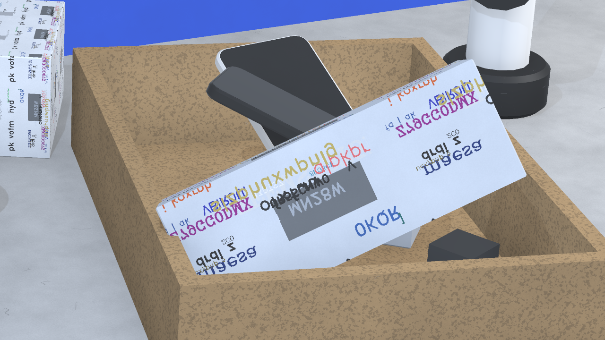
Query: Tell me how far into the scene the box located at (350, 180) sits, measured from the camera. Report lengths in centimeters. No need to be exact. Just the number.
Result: 117
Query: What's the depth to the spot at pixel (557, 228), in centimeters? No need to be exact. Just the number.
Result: 124
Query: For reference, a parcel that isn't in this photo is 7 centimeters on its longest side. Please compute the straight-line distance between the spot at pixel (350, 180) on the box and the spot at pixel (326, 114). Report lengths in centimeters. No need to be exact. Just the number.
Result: 19
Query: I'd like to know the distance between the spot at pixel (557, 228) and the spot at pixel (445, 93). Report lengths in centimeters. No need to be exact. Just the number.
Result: 13
